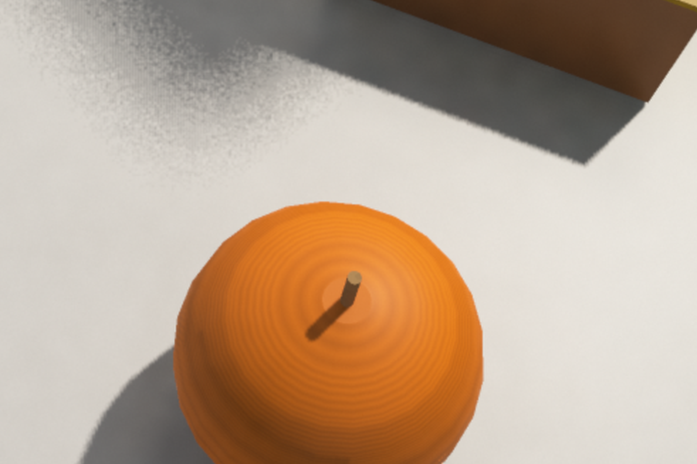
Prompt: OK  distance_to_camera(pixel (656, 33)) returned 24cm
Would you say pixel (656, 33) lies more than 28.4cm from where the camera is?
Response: no

